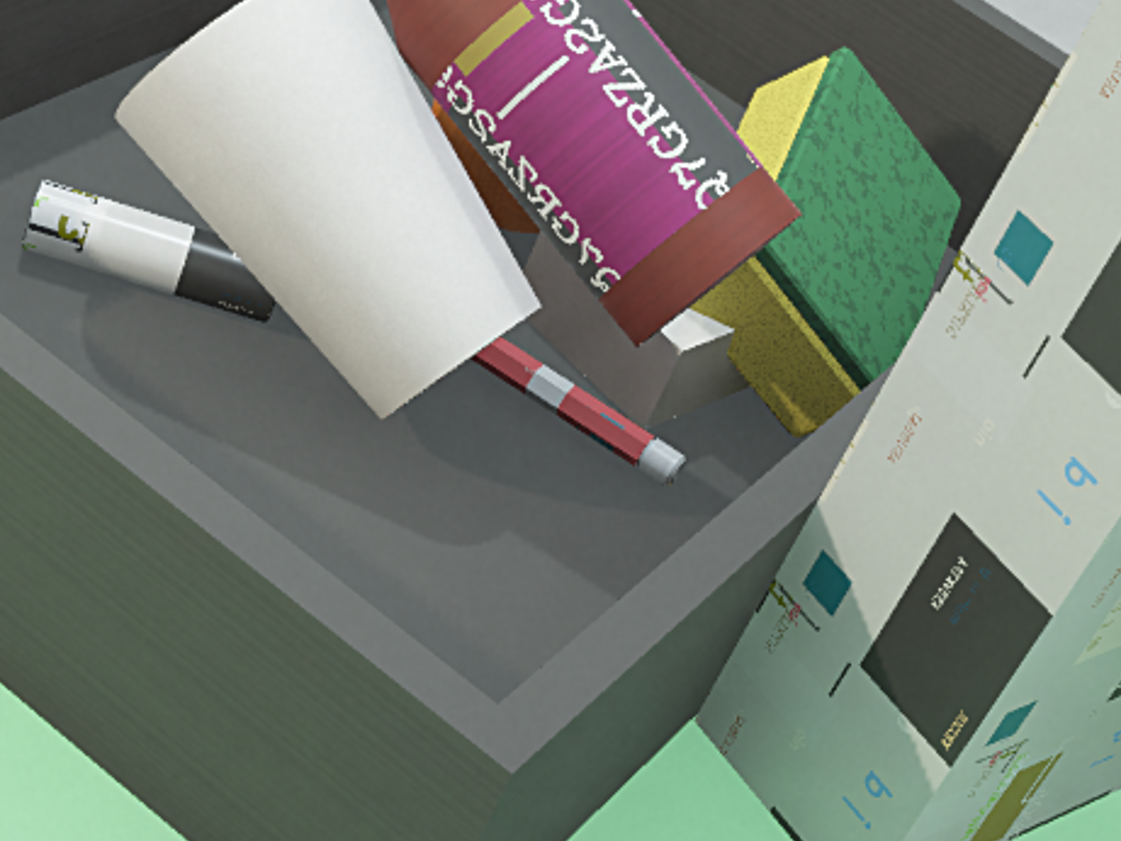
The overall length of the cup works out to 3.9 inches.
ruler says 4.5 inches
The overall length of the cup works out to 4.5 inches.
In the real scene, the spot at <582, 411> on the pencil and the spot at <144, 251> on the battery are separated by 5.5 inches, point to point.
